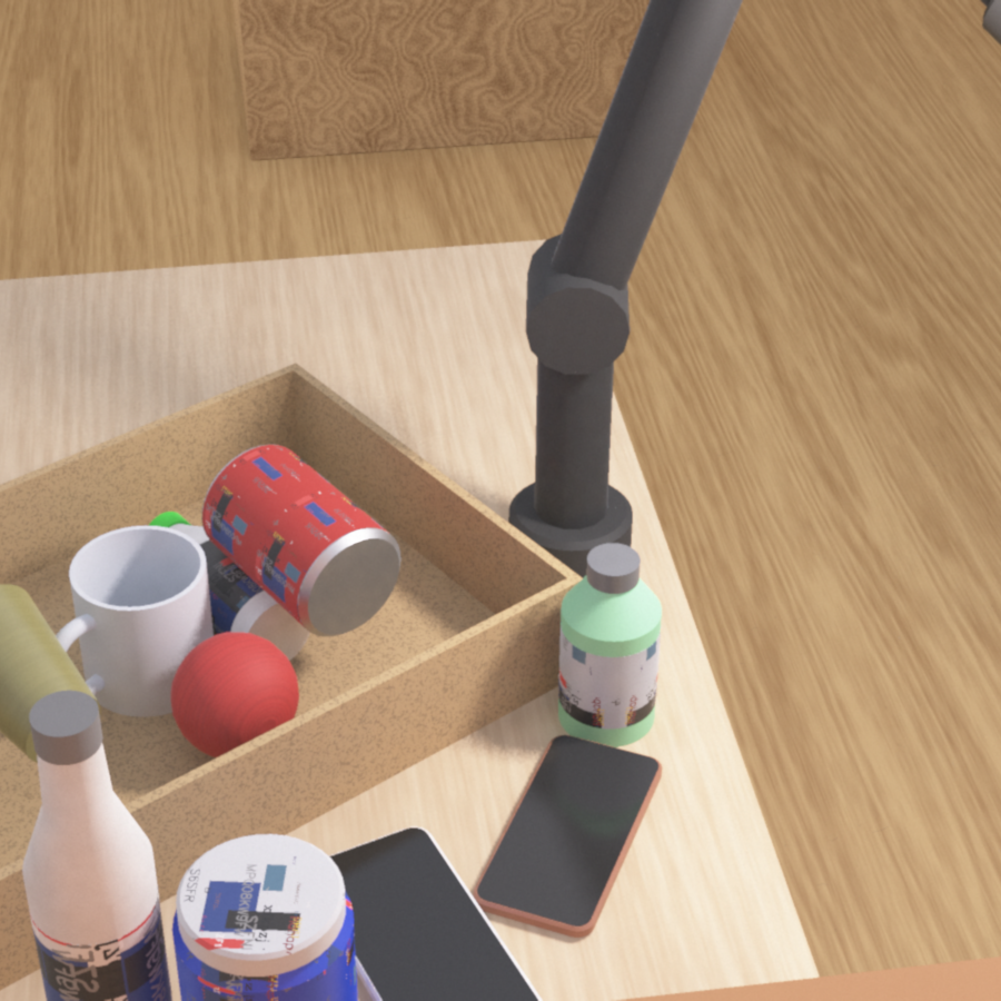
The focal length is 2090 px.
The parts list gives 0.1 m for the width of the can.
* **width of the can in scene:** 0.1 m
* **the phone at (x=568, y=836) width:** 0.1 m
